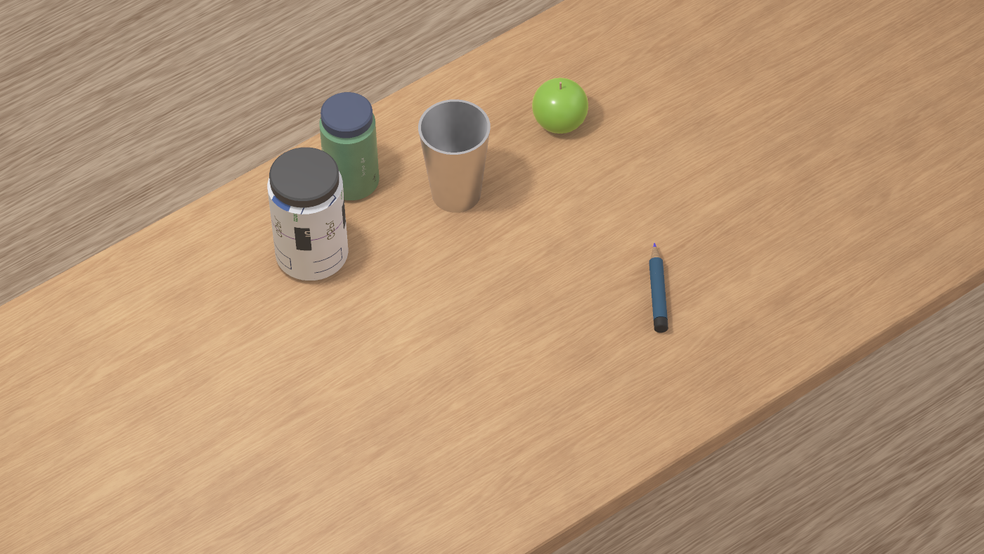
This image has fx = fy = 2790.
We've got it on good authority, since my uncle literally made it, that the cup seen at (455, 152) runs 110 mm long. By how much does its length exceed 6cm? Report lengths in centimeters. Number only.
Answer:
5
